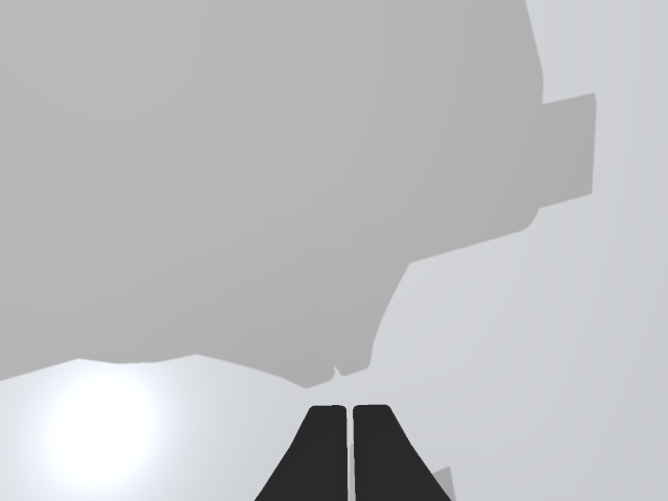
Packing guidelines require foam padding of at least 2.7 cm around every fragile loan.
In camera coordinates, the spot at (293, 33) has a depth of 9 cm.
